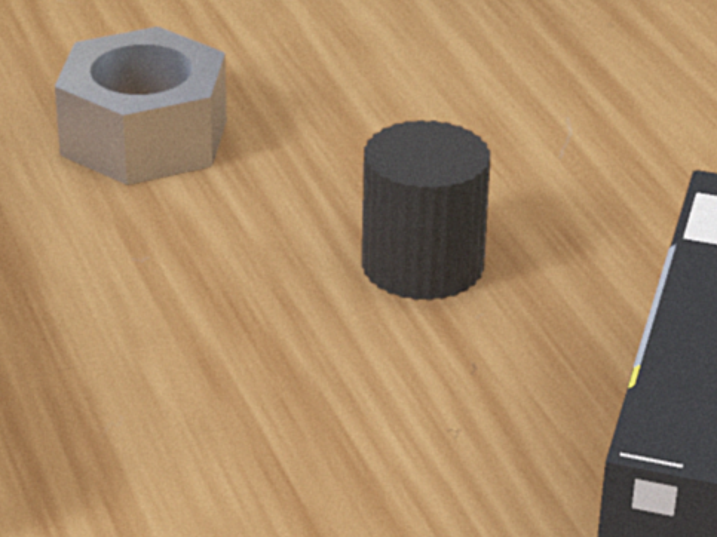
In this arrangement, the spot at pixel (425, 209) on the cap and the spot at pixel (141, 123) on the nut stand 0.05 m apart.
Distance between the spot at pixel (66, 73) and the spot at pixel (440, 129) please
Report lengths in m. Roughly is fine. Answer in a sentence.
I get 0.06 m.
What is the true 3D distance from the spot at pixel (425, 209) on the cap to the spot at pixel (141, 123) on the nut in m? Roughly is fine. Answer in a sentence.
It comes to 0.05 m.
